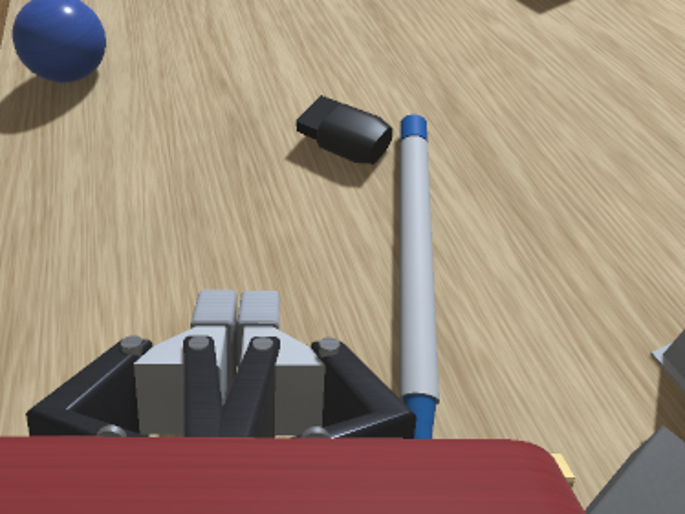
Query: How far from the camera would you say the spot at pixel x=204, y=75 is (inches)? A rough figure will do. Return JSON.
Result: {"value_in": 9}
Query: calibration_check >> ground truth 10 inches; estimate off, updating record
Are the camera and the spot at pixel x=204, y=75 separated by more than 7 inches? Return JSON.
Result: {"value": true}
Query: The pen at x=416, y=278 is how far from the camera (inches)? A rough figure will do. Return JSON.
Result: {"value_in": 7}
